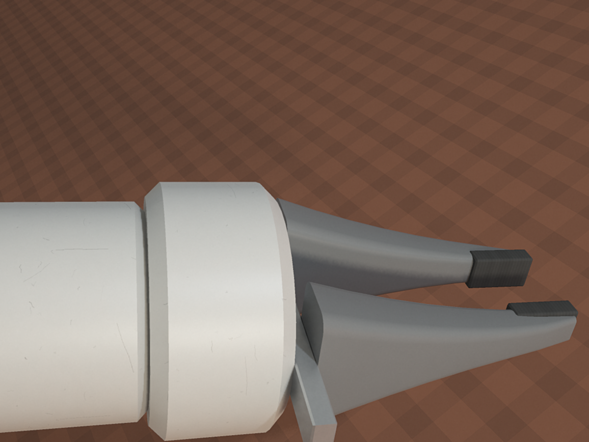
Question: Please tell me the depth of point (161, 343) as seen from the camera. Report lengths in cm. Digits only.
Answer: 16.8

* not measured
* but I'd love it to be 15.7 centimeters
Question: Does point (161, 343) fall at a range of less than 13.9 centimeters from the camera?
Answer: No

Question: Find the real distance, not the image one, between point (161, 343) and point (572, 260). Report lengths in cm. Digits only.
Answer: 25.2

